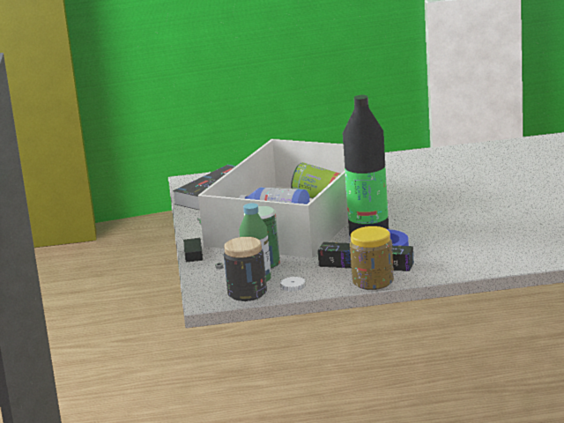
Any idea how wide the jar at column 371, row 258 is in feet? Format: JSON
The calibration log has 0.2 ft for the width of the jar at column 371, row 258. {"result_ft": 0.2}
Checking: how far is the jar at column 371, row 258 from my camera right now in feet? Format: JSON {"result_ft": 6.5}
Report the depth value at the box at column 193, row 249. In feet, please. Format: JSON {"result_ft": 7.1}
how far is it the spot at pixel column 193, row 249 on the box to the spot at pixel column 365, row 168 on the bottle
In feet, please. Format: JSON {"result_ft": 1}
